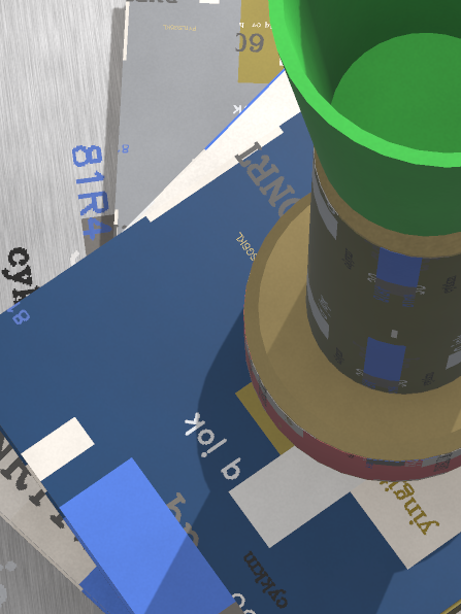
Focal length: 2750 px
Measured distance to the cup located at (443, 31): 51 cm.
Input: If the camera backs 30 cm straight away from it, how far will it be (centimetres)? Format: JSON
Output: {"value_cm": 81}
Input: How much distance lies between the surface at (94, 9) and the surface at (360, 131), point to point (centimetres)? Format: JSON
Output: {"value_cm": 26.6}
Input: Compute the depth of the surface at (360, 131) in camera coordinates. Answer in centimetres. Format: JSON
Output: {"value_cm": 44.2}
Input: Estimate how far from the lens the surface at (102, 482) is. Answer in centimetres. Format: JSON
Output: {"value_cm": 63.1}
